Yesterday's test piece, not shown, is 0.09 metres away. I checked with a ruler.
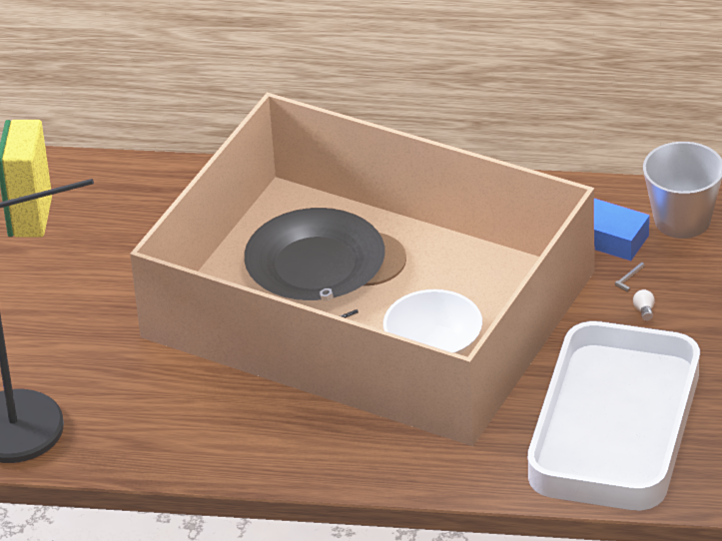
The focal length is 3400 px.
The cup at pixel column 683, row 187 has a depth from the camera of 3.8 metres.
